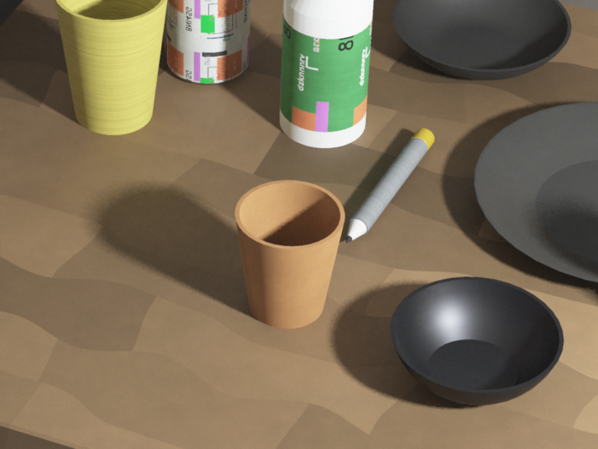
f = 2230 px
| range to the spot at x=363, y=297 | 1.58 m. |
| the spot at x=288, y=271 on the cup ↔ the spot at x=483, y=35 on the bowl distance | 0.41 m. |
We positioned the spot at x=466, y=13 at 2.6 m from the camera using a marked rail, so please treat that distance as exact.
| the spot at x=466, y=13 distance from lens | 2.6 m. |
